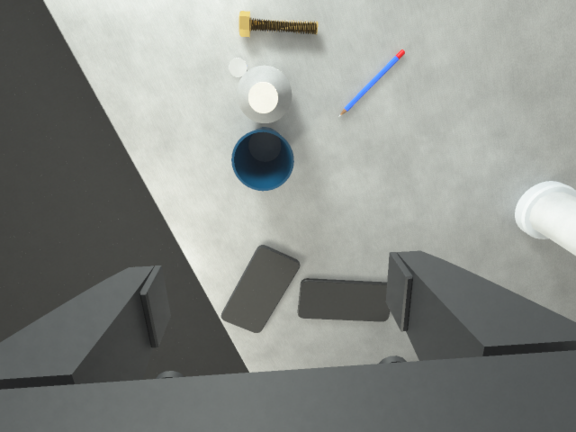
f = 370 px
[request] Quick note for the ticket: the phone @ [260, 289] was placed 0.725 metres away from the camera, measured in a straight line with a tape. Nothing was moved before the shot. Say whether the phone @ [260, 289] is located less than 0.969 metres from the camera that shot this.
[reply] yes
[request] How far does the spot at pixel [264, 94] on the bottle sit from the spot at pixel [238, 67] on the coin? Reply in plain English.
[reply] Taking depth into account, the spot at pixel [238, 67] on the coin and the spot at pixel [264, 94] on the bottle are 0.174 metres apart.
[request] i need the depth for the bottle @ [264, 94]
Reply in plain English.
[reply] The camera sees the bottle @ [264, 94] at a depth of 0.442 metres.
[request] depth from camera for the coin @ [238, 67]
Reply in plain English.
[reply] Measured from the camera, the coin @ [238, 67] is 0.583 metres away.
